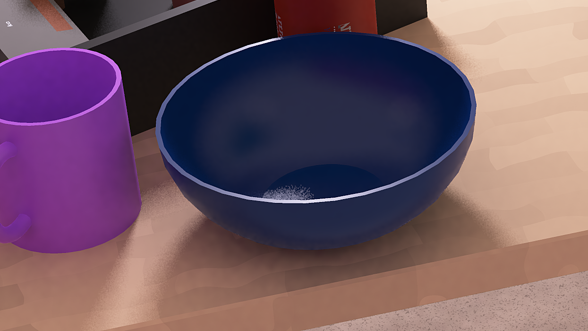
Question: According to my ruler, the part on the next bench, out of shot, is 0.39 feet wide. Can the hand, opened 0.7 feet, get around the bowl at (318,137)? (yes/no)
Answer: yes

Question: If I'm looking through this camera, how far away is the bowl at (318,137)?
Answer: about 4.1 feet

